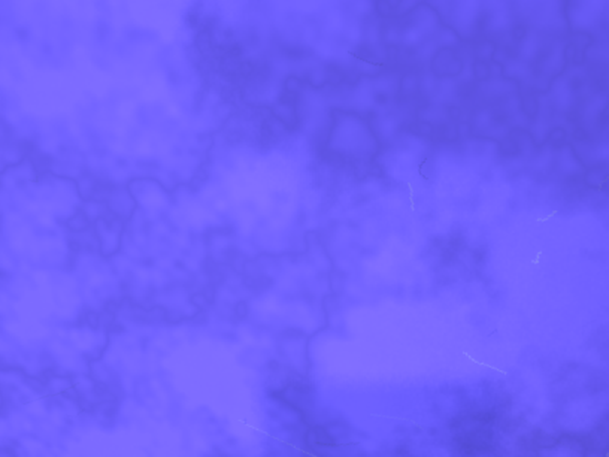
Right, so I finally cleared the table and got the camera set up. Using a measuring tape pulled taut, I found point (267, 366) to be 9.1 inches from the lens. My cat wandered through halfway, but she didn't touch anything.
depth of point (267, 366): 9.1 inches.
